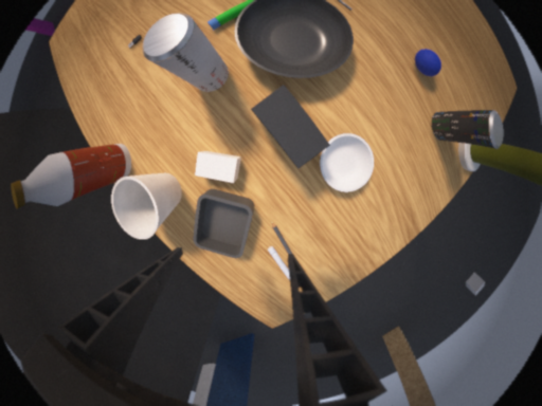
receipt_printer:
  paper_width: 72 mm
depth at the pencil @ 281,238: 289 mm
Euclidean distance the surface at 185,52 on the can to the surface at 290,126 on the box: 121 mm
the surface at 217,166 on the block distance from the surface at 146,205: 141 mm
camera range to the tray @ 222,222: 287 mm
